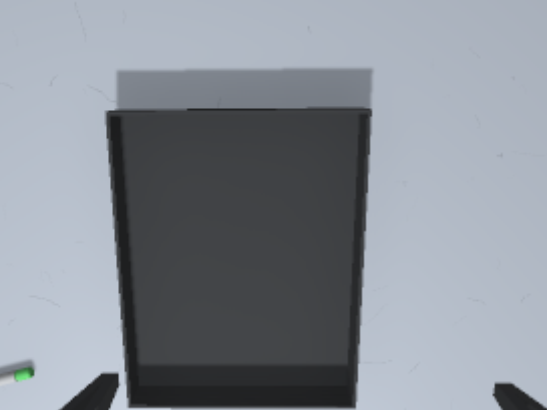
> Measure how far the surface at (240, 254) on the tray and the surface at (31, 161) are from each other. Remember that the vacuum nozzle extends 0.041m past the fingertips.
It's about 0.169m.
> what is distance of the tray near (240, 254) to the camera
About 0.364m.
